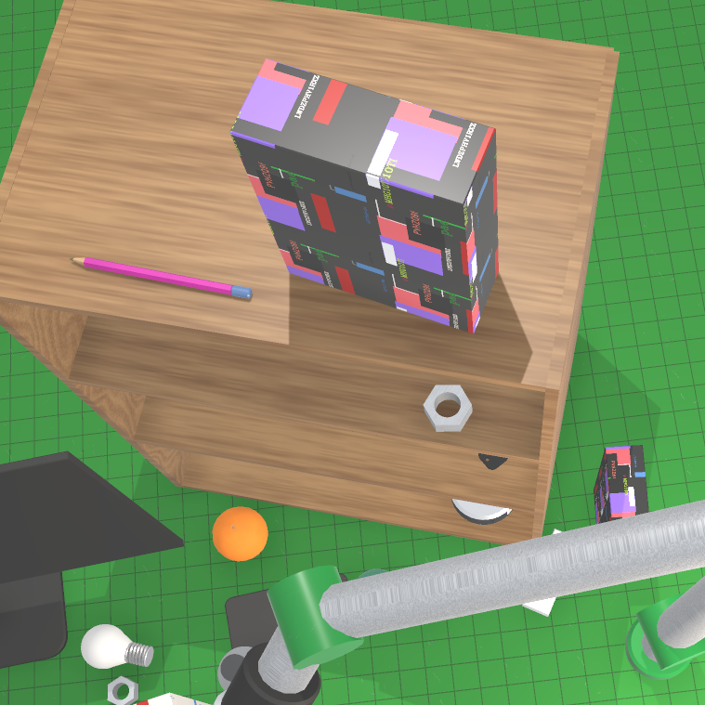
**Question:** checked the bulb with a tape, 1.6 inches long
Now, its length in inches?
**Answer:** 1.6 inches

